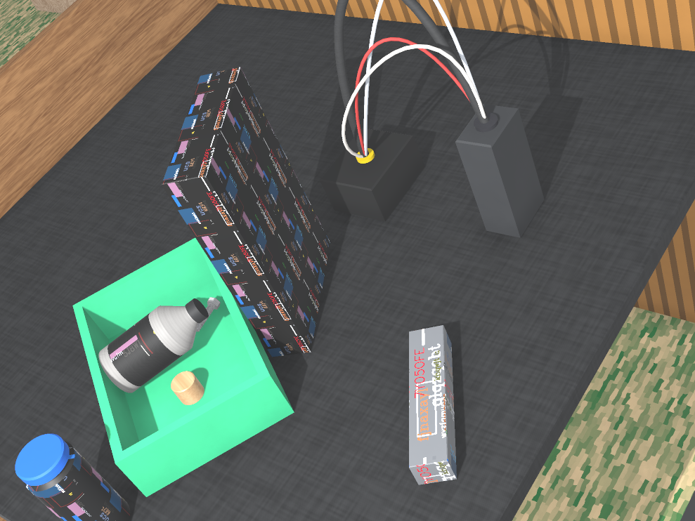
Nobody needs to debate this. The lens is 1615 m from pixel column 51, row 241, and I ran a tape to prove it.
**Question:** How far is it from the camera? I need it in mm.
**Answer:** I think there's been a mix-up: it looks like 1615 millimetres, not 1615 m.

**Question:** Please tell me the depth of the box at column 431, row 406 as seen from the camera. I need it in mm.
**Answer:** 1087 millimetres

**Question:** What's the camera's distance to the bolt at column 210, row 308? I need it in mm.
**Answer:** 1355 millimetres

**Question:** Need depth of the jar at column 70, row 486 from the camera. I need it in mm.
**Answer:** 1082 millimetres

